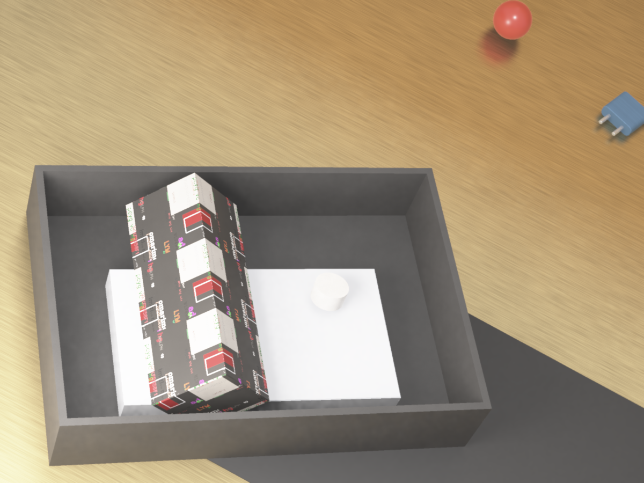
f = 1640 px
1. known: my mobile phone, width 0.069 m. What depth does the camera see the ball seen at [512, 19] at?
approximately 1.8 m
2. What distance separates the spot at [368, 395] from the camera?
approximately 1.5 m
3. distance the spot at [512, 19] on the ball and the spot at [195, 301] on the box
approximately 0.6 m
